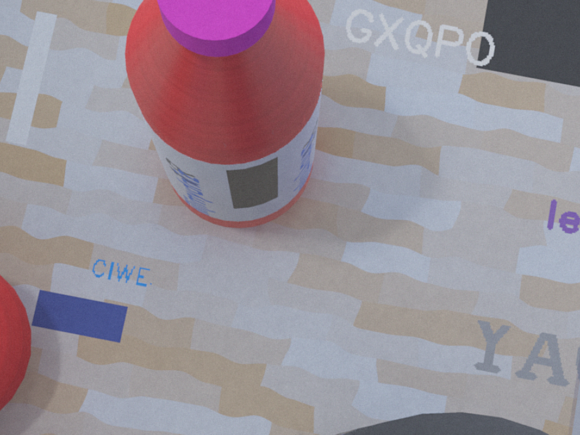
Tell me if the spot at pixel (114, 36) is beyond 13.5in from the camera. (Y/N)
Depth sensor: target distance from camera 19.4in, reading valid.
Y
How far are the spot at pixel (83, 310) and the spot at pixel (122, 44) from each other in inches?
I get 4.2in.
